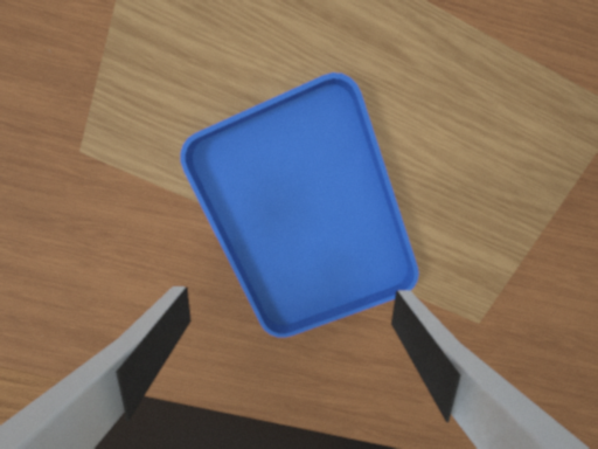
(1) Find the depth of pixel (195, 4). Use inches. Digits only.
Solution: 9
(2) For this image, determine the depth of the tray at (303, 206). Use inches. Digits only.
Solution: 10
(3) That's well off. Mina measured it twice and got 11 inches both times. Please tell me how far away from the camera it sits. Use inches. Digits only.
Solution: 11
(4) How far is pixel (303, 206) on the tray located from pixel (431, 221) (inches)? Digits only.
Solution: 6
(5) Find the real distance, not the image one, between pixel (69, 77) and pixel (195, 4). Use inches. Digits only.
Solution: 6
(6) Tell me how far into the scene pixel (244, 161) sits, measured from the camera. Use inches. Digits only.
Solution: 11
